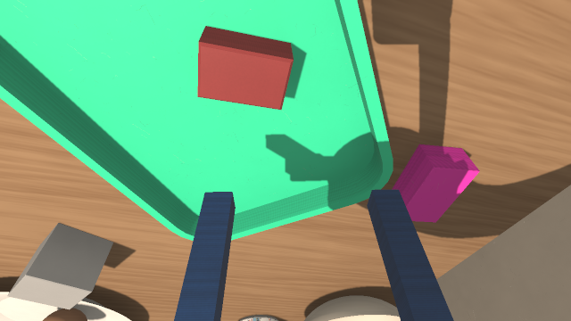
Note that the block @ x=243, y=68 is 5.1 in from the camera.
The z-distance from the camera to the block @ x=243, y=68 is 5.1 in.
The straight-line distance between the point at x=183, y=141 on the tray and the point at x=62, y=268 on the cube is 5.9 in.
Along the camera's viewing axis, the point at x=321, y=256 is 11.8 in out.
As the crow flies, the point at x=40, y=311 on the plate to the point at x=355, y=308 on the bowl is 14.8 in.
